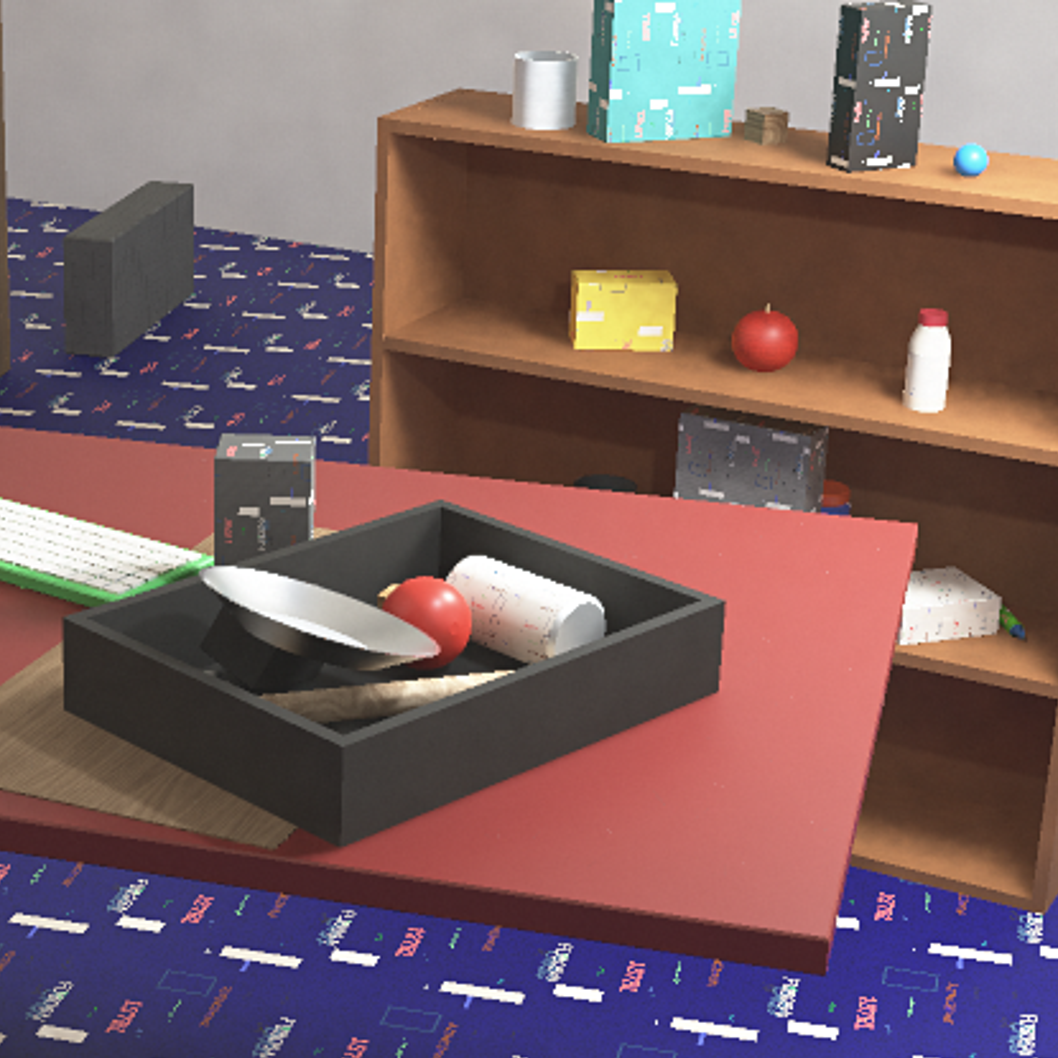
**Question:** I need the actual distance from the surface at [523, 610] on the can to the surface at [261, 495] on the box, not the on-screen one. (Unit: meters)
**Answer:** 0.25 m.

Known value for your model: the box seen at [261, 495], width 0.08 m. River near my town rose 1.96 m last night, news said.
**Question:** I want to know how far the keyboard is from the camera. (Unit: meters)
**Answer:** 2.33 m.

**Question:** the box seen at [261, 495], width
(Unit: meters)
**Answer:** 0.08 m.

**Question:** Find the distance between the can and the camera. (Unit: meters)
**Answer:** 2.08 m.

